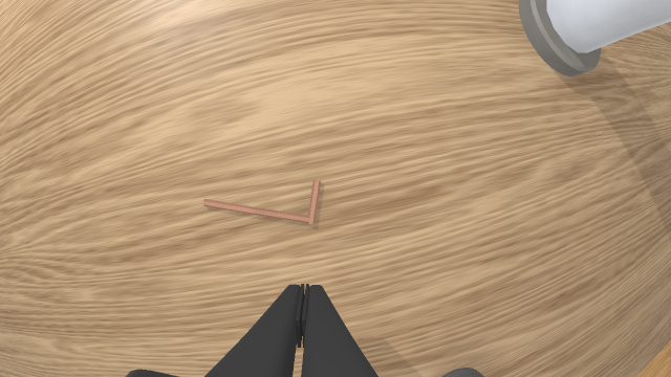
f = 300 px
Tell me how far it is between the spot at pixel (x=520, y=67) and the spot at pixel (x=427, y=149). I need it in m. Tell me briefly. I get 0.107 meters.
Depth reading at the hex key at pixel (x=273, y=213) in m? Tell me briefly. About 0.179 meters from the camera.
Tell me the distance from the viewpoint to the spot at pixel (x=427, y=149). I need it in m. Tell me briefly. I'd say 0.187 meters.
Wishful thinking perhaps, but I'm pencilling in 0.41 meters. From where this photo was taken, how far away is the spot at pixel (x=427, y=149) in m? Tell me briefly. Maybe 0.187 meters.
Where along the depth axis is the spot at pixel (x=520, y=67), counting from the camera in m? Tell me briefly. Close to 0.189 meters.
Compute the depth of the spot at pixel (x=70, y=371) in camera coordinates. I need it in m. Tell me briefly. Looks like 0.177 meters.
